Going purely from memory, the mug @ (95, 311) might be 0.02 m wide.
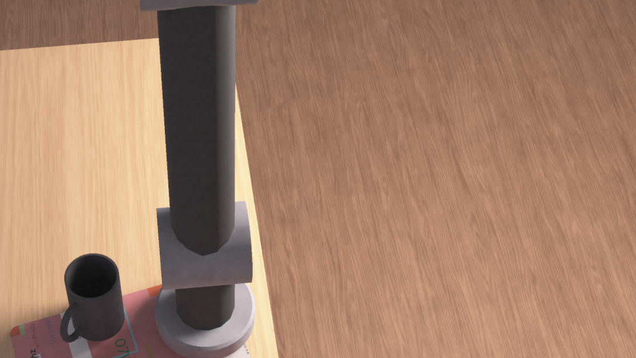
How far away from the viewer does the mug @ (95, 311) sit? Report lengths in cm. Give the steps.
Real size ≈ 7.2 cm
Edge pixels: (67, 298), (122, 298)
Size in the image = 122 - 67 = 55 px
Focal length ≈ 1160 px
Depth = focal length * real size / size in the image = 1160 * 7.2 / 55 = 151.9 cm
